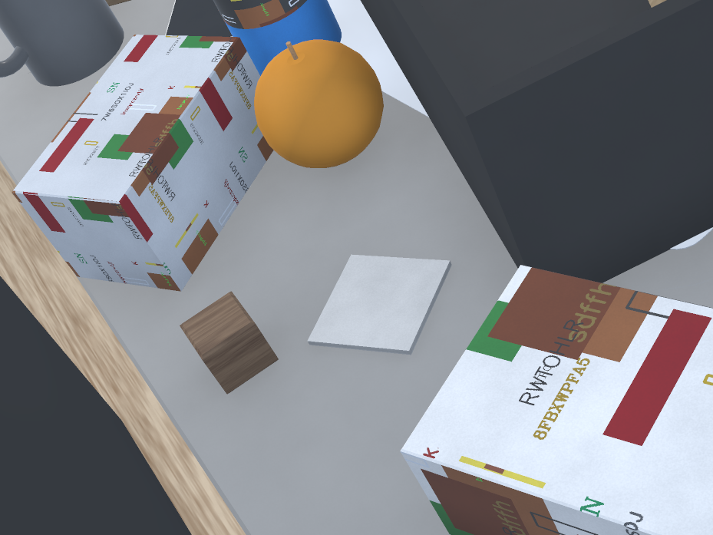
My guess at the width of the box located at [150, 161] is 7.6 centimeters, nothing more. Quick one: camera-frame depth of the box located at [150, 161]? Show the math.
Actual size ~ 10.0 cm
Edge pixels: (84, 99), (231, 214)
Size in the image = sqrt((231 - 84)**2 + (214 - 99)**2) = 187 px
Focal length ~ 1320 px
Depth = focal length * actual size / size in the image = 1320 * 10.0 / 187 = 70.6 cm
